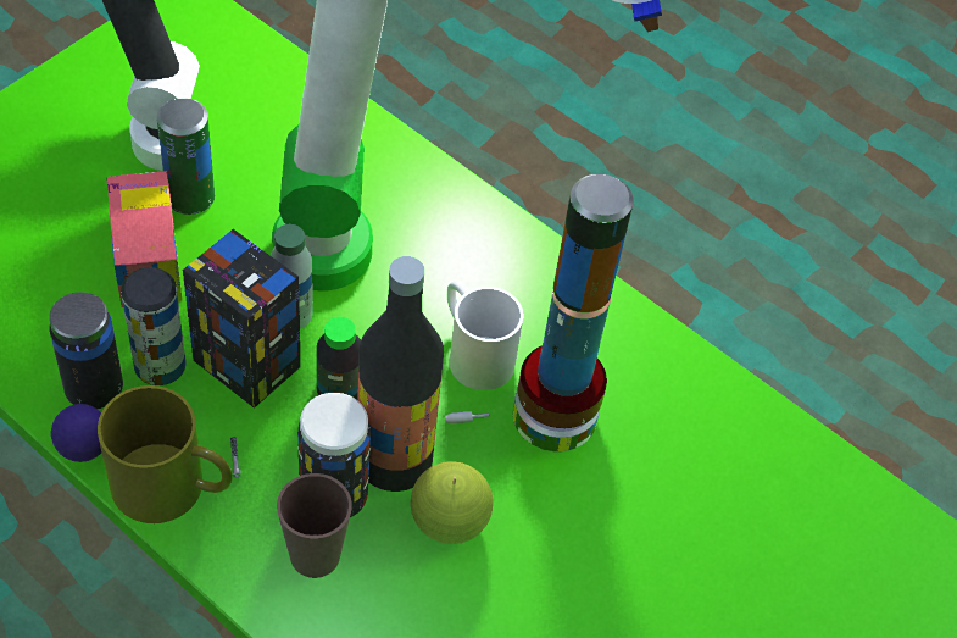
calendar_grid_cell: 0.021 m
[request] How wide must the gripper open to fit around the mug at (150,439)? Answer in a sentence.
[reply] Edge to edge, the mug at (150,439) spans 0.1 m.
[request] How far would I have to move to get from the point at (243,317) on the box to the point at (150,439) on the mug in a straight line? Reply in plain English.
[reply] Straight-line distance, the point at (243,317) on the box to the point at (150,439) on the mug: 0.17 m.
